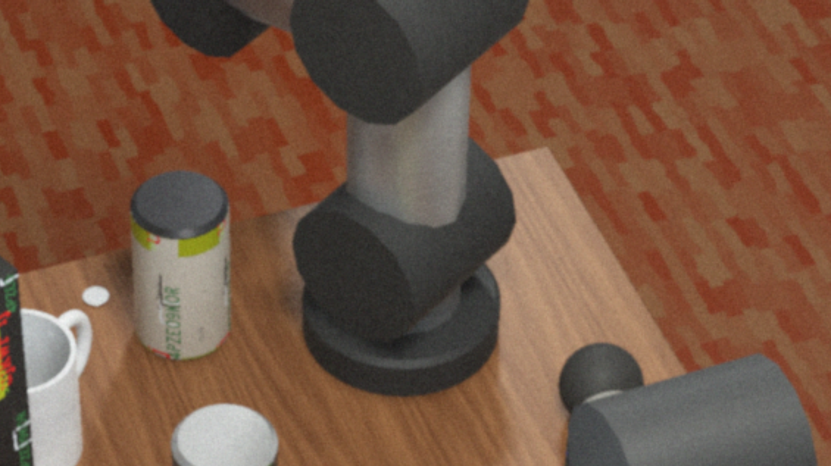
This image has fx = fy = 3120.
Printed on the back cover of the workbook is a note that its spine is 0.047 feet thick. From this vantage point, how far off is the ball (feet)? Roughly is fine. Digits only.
7
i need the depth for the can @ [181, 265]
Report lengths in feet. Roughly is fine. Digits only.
7
